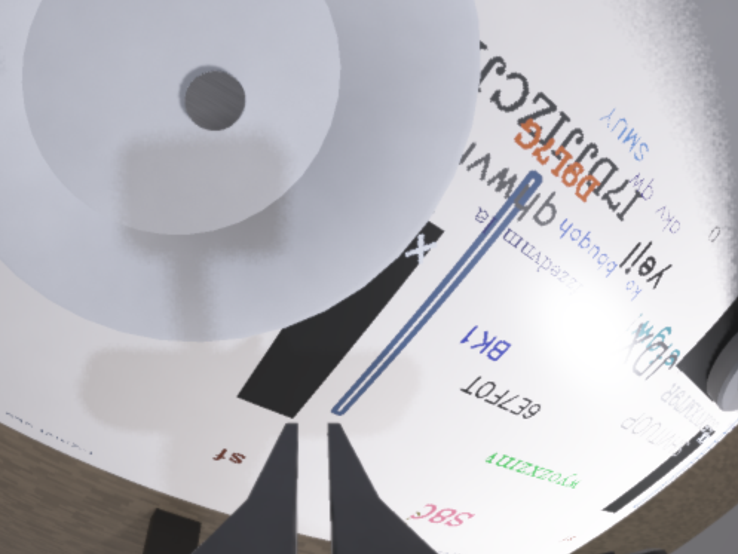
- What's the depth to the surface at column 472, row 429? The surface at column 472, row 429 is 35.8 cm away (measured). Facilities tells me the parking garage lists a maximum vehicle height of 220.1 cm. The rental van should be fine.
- 35.8 cm.
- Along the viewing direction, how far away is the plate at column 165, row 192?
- 22.2 cm.
